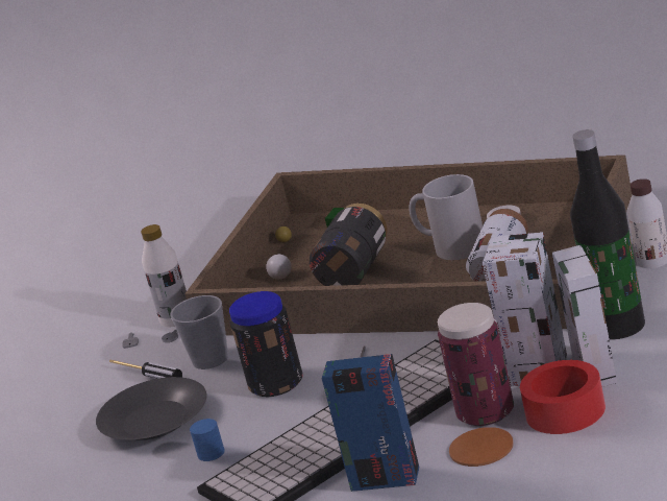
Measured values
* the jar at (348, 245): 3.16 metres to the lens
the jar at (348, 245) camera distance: 3.16 metres
